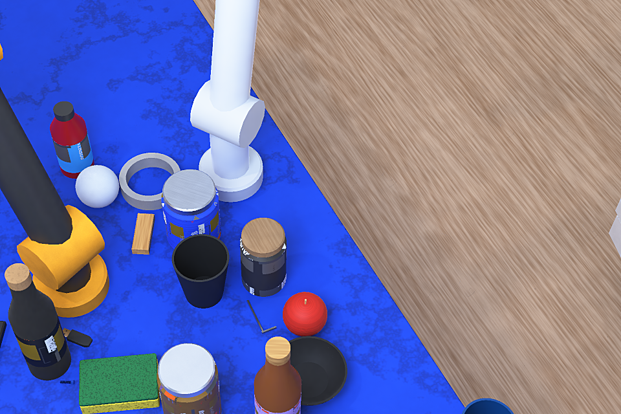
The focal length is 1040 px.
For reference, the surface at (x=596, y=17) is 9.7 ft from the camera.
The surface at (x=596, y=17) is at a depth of 9.7 ft.
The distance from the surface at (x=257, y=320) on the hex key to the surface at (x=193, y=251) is 0.5 ft.
